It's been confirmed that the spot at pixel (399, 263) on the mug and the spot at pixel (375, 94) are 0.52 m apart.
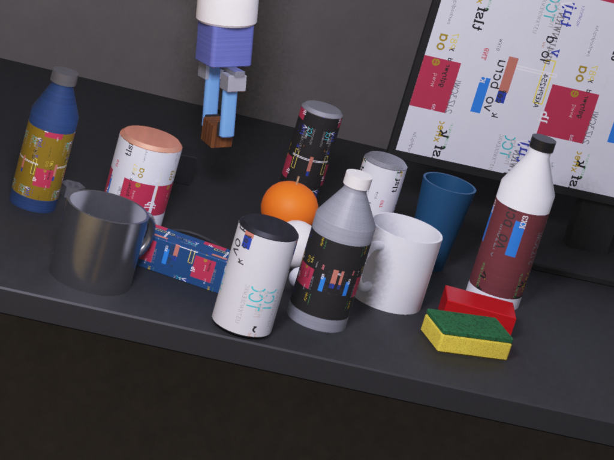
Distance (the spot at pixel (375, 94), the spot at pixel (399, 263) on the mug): 0.52 m
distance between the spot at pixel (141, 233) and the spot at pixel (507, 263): 0.42 m
